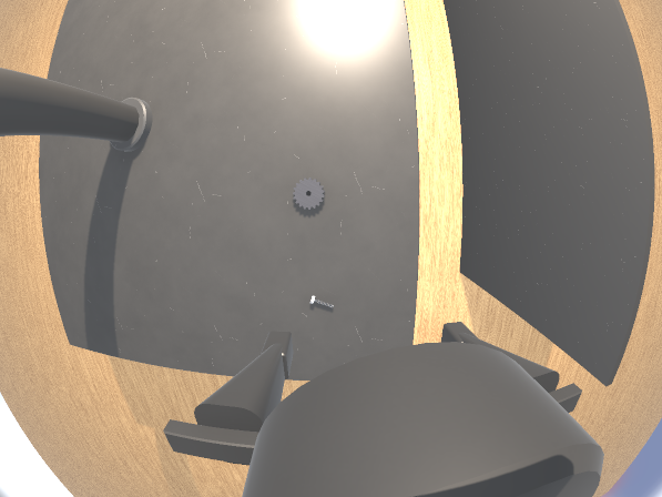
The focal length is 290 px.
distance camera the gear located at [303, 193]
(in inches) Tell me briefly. Around 14.6 in.
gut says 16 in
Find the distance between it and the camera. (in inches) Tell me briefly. The depth is 14.6 in.
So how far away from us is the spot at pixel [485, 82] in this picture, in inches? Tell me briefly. Approximately 27.2 in.
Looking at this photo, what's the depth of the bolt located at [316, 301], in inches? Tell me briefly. I'd say 15.9 in.
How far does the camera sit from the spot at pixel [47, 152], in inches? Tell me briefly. 14.5 in.
